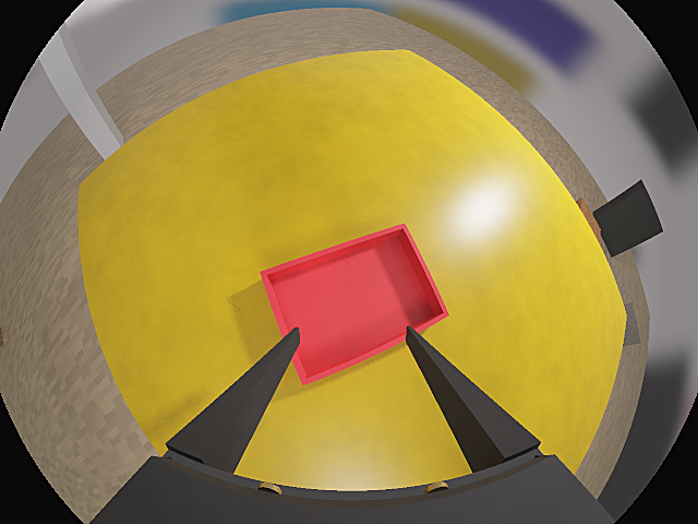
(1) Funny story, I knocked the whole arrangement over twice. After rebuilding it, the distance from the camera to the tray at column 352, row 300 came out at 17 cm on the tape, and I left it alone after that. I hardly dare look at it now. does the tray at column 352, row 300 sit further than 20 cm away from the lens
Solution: no
